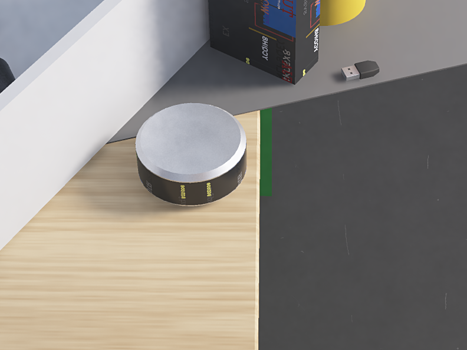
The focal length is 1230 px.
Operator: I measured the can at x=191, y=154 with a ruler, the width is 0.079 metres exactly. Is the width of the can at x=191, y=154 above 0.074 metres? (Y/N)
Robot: Y
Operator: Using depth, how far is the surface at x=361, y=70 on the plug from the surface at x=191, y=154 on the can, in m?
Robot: 0.176 metres
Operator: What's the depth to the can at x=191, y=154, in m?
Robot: 0.882 metres
